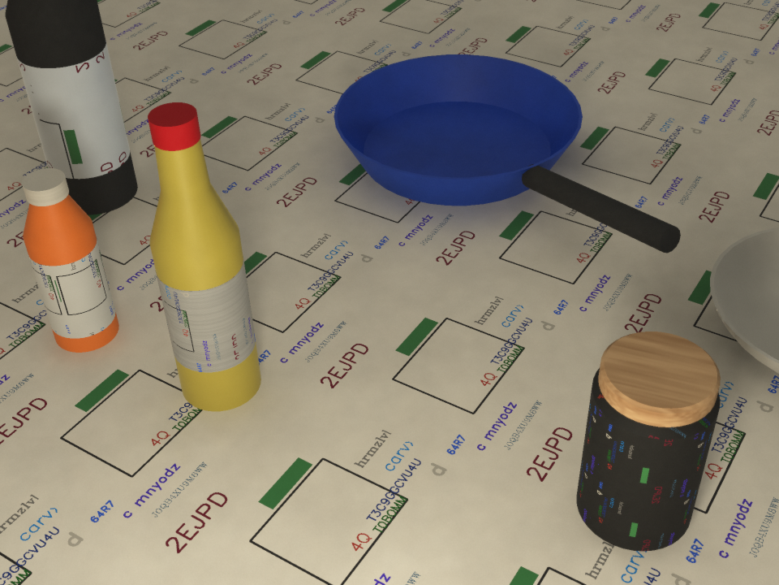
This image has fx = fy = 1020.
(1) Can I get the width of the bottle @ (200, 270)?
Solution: Approximately 57 millimetres
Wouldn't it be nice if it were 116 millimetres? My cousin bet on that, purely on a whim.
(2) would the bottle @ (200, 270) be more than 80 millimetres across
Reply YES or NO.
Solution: NO
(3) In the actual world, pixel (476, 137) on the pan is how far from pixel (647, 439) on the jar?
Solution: Approximately 516 millimetres
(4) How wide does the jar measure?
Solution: Approximately 71 millimetres
